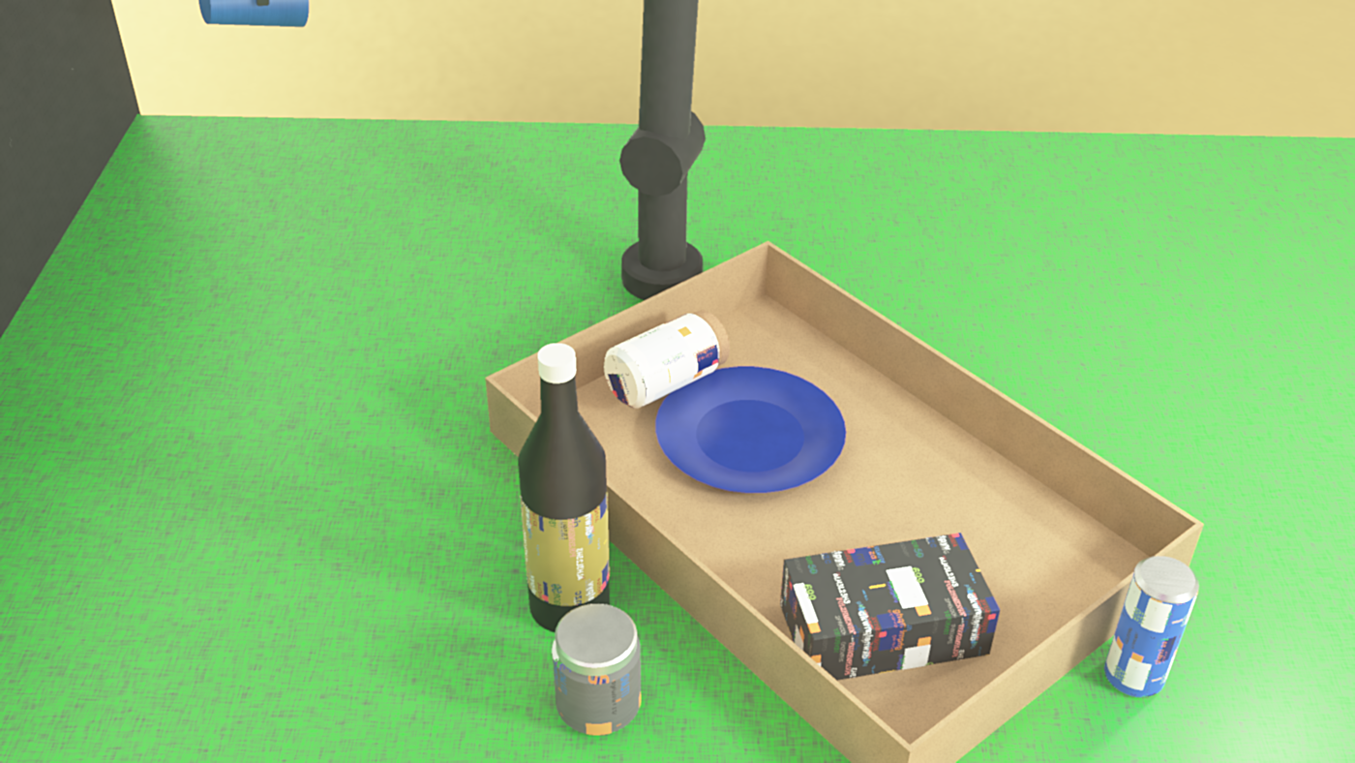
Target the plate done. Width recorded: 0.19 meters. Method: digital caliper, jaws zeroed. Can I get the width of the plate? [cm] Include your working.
Physical size ≈ 19.0 cm, as given
So the width is 19.0 cm.
